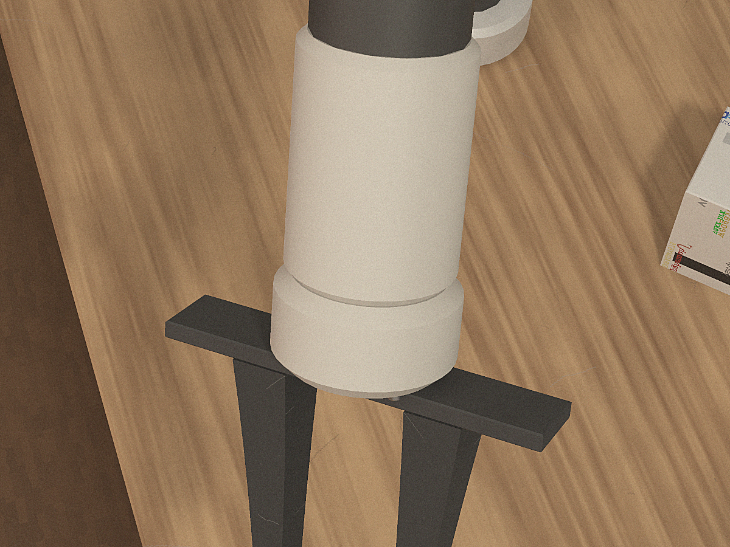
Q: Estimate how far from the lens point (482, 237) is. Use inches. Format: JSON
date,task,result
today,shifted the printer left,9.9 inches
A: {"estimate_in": 37.2}
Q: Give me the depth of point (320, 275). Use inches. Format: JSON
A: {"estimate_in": 18.6}
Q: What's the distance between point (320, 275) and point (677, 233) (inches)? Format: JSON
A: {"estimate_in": 18.4}
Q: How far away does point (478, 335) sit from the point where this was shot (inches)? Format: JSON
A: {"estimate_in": 35.9}
